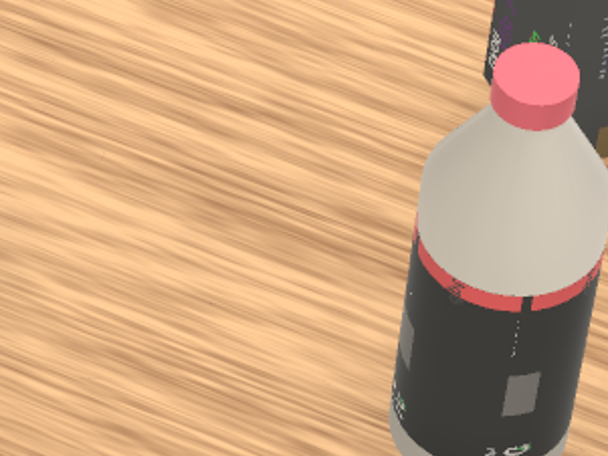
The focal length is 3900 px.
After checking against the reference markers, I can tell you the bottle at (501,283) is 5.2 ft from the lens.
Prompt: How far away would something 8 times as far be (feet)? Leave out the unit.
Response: 41.6

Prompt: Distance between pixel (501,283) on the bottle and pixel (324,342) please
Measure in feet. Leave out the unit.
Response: 0.6

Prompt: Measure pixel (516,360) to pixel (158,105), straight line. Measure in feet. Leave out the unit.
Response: 0.9

